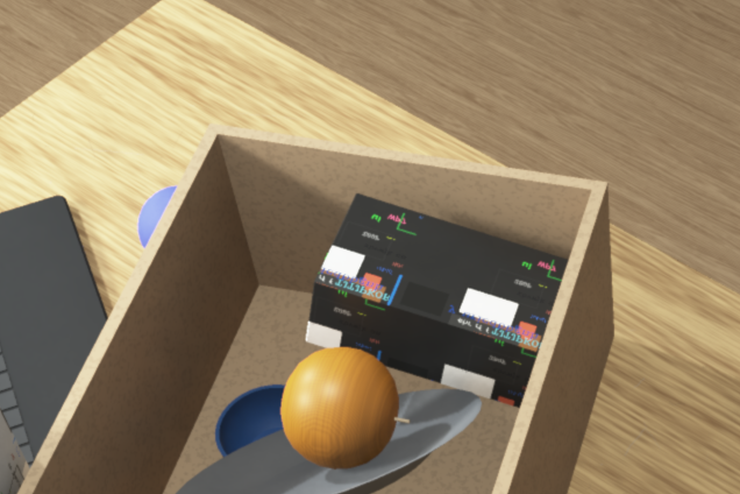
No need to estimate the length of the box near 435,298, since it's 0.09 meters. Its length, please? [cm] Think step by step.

Real size = 9.0 cm (from the question)
No estimate is needed, so the answer is 9.0 cm.
